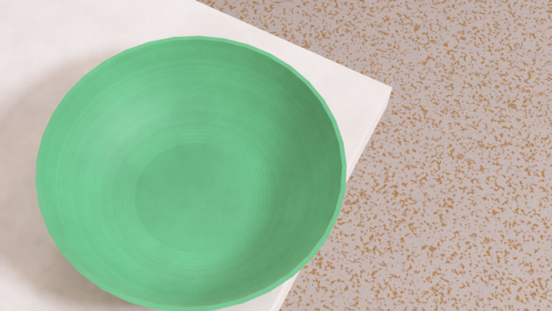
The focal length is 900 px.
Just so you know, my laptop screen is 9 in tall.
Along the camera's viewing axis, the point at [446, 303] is 58.8 in out.
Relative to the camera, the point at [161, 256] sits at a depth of 22.9 in.
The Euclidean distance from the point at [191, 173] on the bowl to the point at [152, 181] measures 1 in.
